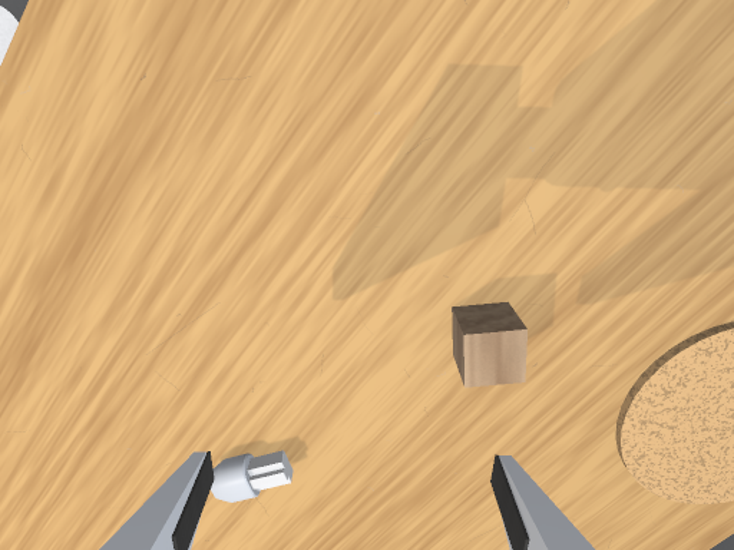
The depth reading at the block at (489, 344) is 14.9 centimeters.
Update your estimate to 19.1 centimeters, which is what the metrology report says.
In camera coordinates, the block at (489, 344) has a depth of 19.1 centimeters.
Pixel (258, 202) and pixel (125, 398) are 12.9 centimeters apart.
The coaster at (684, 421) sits 23.5 centimeters from the camera.
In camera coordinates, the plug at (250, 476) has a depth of 23.5 centimeters.
